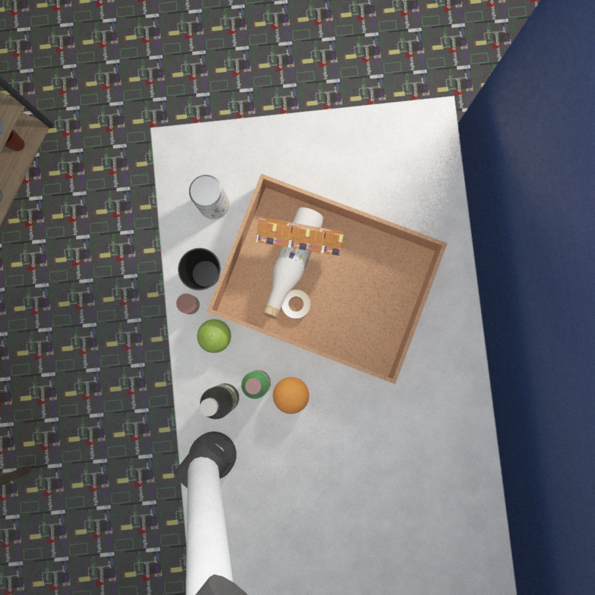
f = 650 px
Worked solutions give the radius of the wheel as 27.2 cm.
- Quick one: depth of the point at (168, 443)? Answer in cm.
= 221.5
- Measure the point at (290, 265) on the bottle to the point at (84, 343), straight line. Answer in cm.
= 122.2
